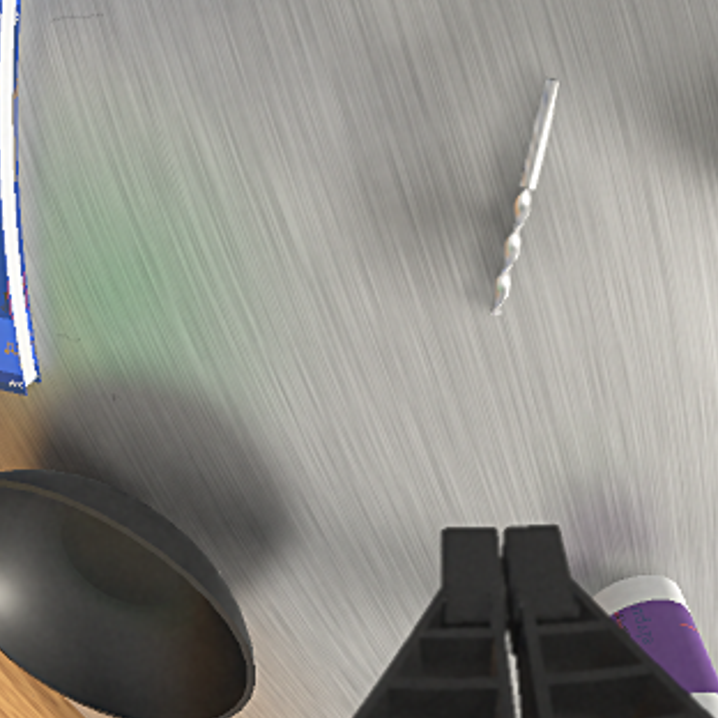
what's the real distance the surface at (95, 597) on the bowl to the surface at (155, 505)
7.5 cm
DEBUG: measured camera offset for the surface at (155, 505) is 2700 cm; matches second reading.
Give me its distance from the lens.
2700 cm can't be right. It looks like about 23.5 cm.
